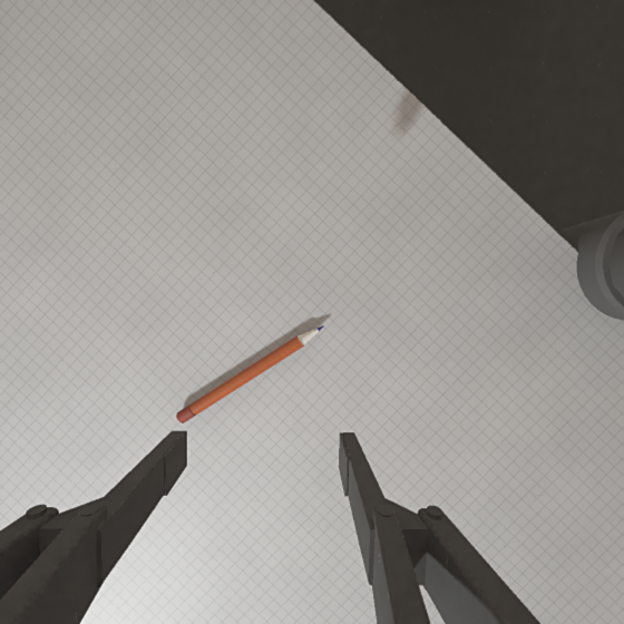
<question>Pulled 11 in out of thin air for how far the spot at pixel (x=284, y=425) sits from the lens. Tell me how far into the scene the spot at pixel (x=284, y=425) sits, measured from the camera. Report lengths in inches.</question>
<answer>approximately 10 in</answer>
